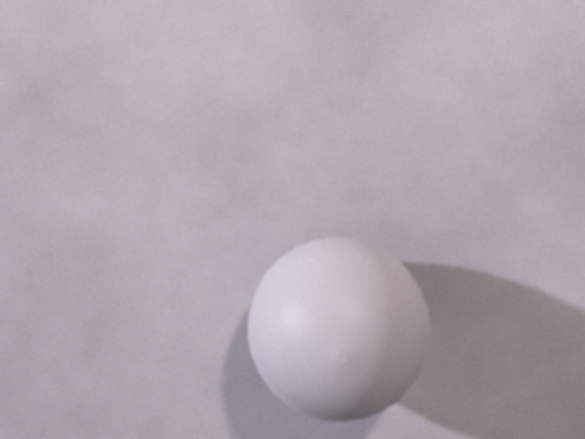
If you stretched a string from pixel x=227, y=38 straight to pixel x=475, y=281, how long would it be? 12cm
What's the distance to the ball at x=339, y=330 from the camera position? 20.7cm
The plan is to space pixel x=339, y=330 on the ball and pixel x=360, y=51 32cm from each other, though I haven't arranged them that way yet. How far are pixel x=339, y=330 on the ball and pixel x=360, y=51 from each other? 9.8cm
